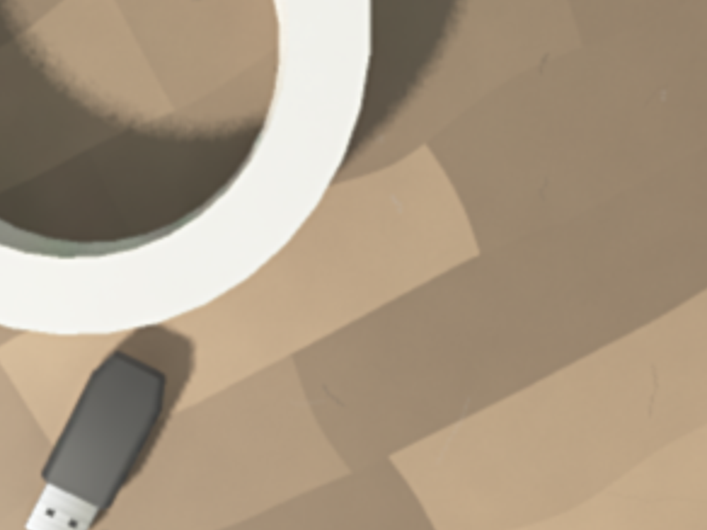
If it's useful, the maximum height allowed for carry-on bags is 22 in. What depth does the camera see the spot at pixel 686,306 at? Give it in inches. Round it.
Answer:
The spot at pixel 686,306 sits 8 in from the camera.
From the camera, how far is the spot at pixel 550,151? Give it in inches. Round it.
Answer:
Along the camera's viewing axis, the spot at pixel 550,151 is 8 in out.
